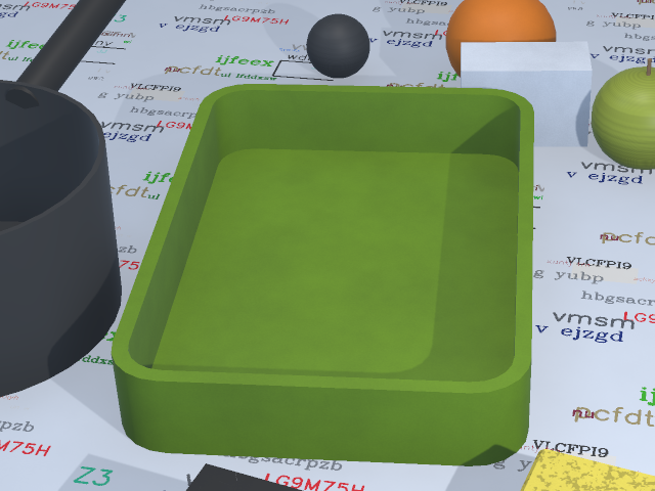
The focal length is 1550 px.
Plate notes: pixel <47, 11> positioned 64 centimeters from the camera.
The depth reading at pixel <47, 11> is 64 centimeters.
